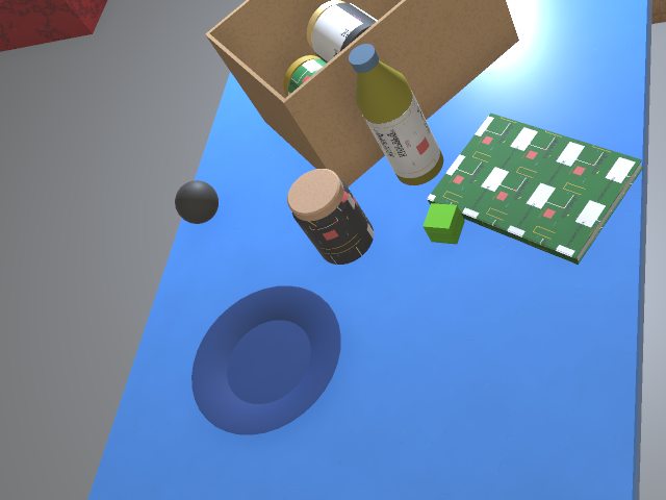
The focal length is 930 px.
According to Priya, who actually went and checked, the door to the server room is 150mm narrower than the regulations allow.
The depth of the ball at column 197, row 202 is 1190mm.
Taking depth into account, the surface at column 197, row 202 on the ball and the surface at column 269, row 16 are 257mm apart.
